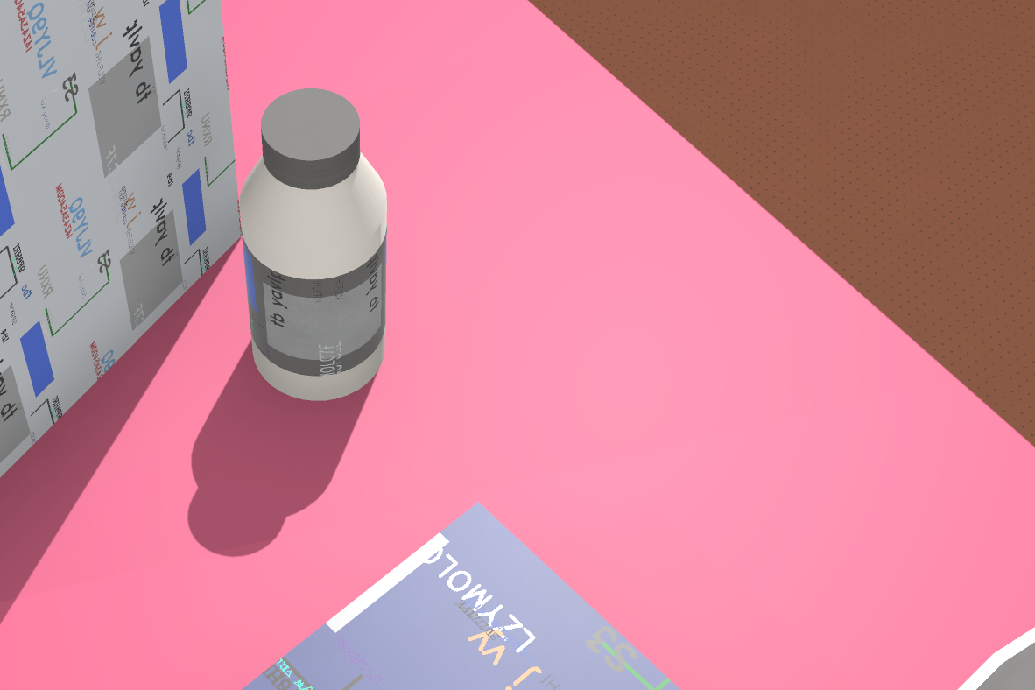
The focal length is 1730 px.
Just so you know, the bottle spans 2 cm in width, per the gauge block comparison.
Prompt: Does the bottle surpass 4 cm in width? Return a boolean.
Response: false

